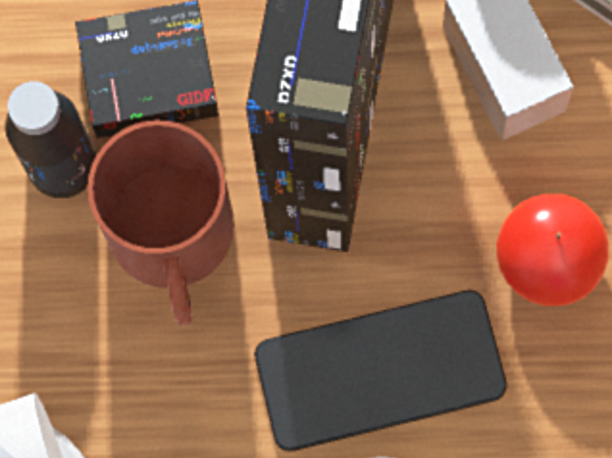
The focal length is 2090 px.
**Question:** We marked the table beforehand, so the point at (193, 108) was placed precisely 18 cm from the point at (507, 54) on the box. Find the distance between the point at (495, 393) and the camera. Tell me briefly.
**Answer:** 115.9 cm from the camera.

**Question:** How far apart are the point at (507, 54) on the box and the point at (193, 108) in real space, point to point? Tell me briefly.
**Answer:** It comes to 18 cm.

